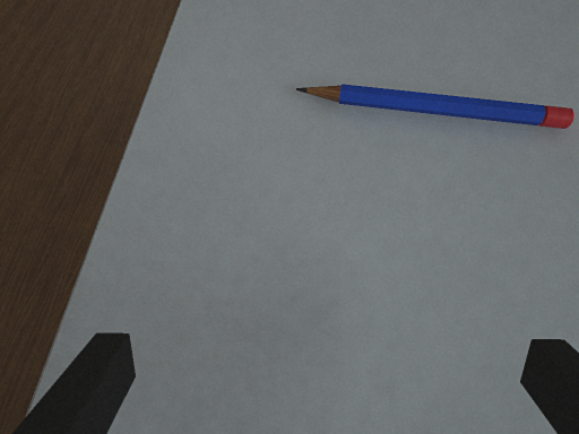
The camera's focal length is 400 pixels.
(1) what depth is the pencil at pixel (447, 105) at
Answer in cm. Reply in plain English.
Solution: The depth of the pencil at pixel (447, 105) is 20 centimeters.
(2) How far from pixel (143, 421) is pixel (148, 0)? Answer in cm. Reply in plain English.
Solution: A straight line from pixel (148, 0) to pixel (143, 421) would be 185.9 centimeters long.
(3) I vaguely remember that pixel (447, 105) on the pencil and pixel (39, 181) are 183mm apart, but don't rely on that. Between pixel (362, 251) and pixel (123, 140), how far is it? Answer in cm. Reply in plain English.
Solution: The vector from pixel (123, 140) to pixel (362, 251) has a length of 122.4 centimeters.
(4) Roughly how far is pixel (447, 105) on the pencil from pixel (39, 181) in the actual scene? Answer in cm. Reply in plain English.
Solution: The direct distance between pixel (447, 105) on the pencil and pixel (39, 181) works out to 124.9 centimeters.
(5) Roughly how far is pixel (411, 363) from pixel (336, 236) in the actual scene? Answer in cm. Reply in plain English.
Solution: From pixel (411, 363) to pixel (336, 236) it is 5.6 centimeters.
